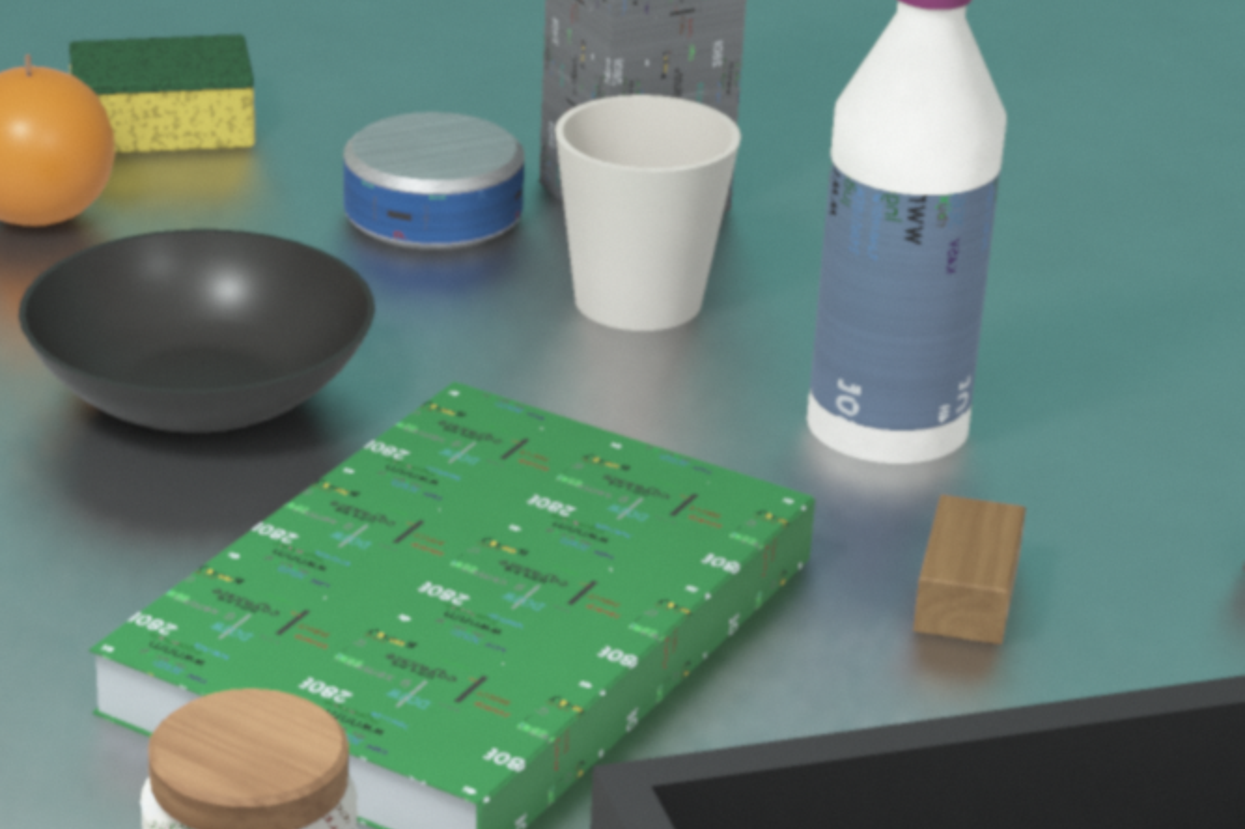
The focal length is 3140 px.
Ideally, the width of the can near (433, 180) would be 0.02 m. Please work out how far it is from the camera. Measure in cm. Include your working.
Real span ≈ 8.3 cm
Edge pixels: (344, 181), (523, 181)
Span in the image = 523 − 344 = 179 px
Distance = focal length × real span ÷ span in the image = 3140 × 8.3 ÷ 179 = 145.6 cm
